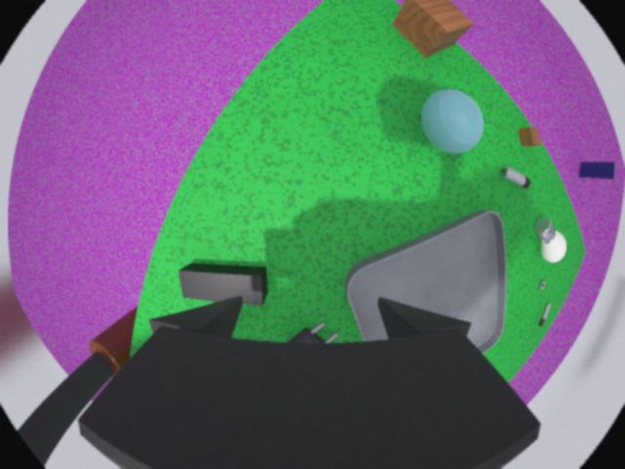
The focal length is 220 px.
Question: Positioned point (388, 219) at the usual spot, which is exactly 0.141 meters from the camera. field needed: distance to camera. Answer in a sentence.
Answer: That's 0.141 meters.

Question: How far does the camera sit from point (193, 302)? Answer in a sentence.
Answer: The camera is 0.152 meters from point (193, 302).

